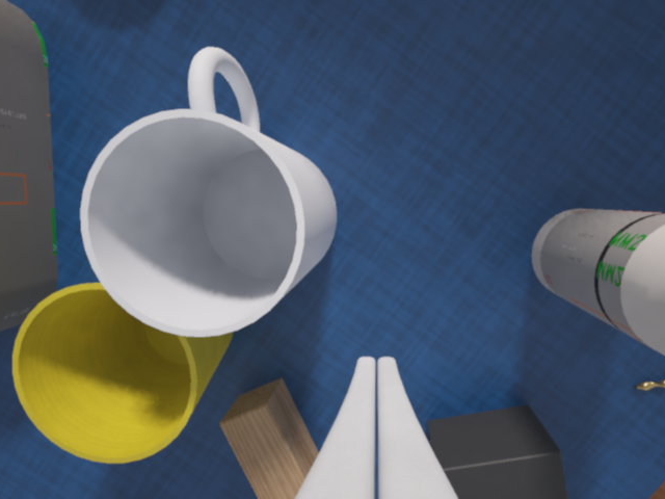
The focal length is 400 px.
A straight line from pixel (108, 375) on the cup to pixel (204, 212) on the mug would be 11.3 cm long.
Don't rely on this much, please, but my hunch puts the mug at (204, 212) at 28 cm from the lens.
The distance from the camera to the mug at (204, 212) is 27.4 cm.
